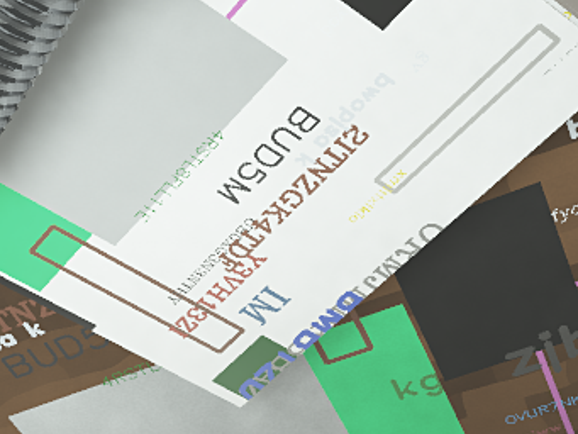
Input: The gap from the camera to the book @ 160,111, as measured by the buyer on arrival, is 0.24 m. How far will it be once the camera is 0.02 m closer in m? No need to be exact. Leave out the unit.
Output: 0.22
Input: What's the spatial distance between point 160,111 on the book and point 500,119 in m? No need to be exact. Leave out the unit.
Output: 0.07
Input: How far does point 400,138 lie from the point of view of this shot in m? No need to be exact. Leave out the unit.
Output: 0.25
